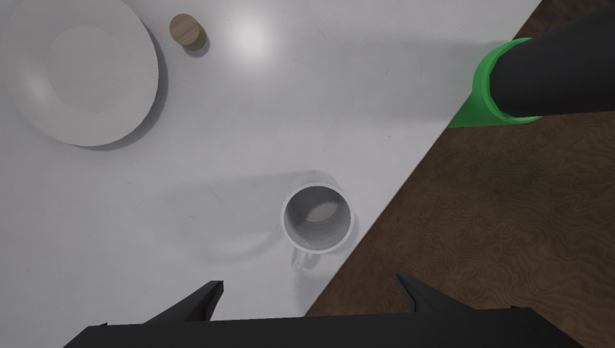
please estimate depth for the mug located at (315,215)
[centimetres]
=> Roughly 33.1 cm.
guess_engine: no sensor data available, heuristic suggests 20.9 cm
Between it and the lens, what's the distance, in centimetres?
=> Close to 33.1 cm.
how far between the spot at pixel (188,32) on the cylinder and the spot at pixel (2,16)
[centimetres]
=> They're about 21.2 cm apart.
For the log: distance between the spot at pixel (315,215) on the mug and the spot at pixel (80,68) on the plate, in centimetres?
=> Straight line: 31.2 cm.
